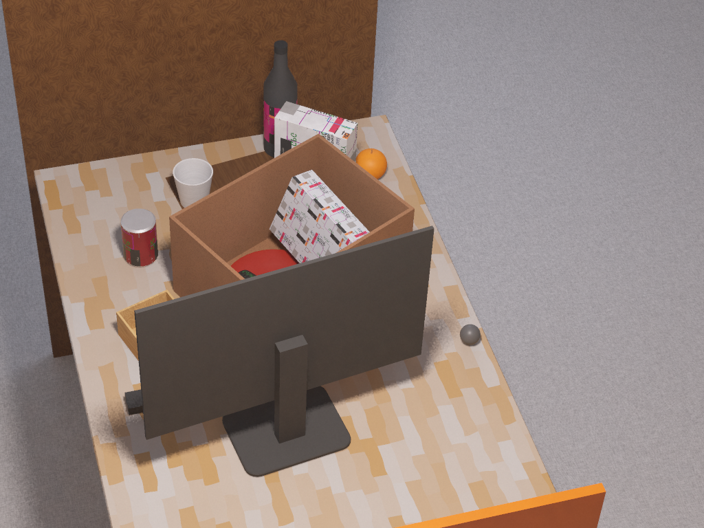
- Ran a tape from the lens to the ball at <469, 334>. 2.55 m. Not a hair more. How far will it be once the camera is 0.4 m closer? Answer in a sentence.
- Going by the figure you gave, it's 2.15 m.
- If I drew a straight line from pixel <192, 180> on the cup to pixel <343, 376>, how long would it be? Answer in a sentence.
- The Euclidean distance from pixel <192, 180> on the cup to pixel <343, 376> measures 0.56 m.
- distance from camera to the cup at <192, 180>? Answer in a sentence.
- Relative to the camera, the cup at <192, 180> sits at a depth of 2.78 m.
